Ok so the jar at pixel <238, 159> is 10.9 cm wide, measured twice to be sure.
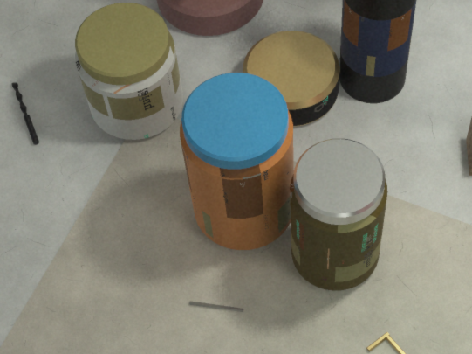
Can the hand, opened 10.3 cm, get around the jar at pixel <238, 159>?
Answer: No.
